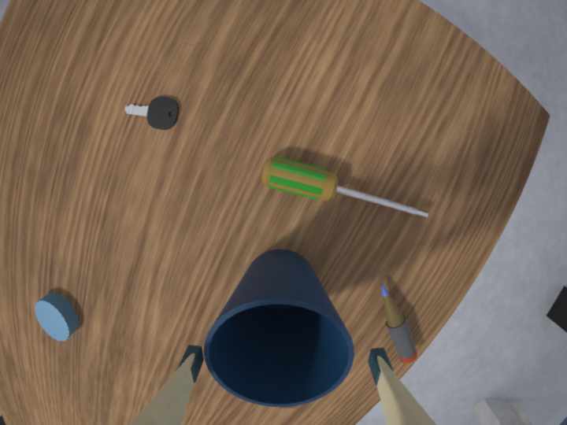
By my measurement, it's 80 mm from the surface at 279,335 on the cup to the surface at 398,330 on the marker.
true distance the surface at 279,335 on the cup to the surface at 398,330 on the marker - 80 mm
